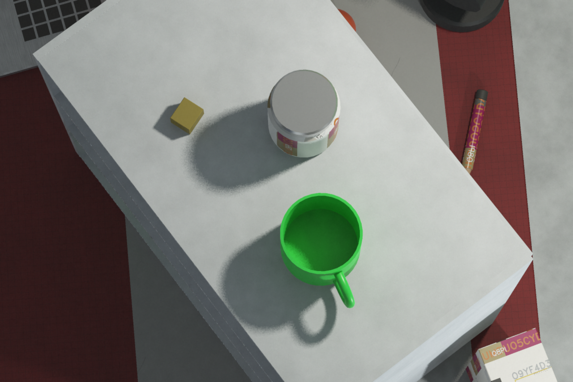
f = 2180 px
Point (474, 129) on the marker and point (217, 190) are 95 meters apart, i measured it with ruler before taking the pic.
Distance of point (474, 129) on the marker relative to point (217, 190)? I think there's been a mix-up: it looks like 0.6 meters, not 95 meters.
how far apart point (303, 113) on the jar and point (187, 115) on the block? About 0.15 meters, straight-line.
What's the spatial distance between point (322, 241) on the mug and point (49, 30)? Somewhere around 0.7 meters.
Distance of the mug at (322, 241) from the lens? The depth is 2.33 meters.
